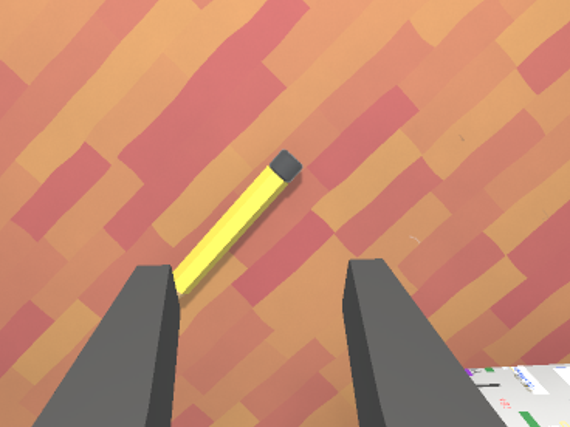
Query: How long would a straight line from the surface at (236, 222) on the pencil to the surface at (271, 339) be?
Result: 57 mm
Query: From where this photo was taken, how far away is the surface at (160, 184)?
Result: 206 mm
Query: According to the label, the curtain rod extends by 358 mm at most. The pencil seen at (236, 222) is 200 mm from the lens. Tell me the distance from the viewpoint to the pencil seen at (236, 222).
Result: 200 mm
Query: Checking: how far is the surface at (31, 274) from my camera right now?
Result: 212 mm
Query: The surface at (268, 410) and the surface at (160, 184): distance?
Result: 110 mm
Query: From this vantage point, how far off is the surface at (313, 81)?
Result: 200 mm
